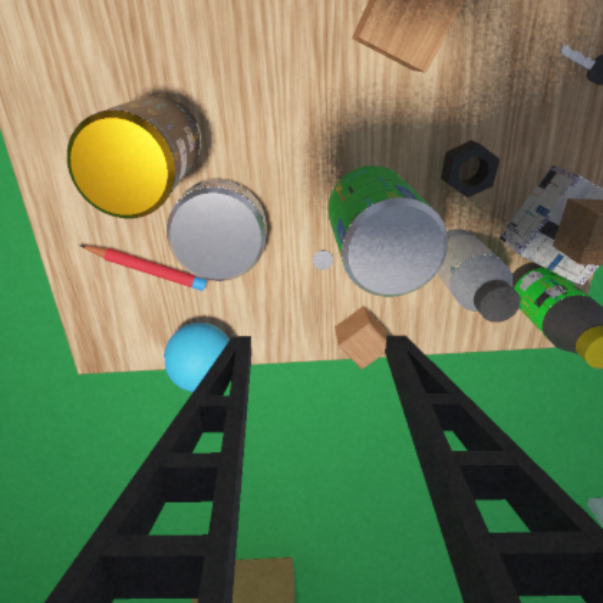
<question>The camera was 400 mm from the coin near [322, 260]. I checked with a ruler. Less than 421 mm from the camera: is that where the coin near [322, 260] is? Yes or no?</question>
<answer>yes</answer>
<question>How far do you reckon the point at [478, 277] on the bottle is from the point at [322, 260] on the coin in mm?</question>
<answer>126</answer>
